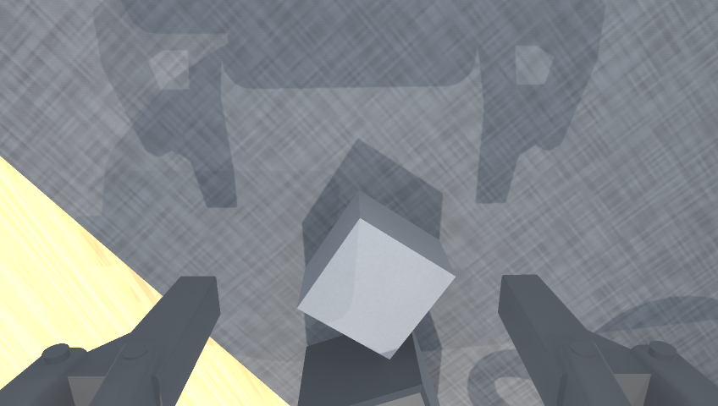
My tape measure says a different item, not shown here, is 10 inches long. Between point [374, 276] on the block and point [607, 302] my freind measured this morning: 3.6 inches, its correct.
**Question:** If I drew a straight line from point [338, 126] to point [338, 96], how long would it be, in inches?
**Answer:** 0.4

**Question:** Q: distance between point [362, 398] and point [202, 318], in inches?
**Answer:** 2.1

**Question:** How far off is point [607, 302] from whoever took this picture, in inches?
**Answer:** 6.6

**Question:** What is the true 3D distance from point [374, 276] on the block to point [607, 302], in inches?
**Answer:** 3.6

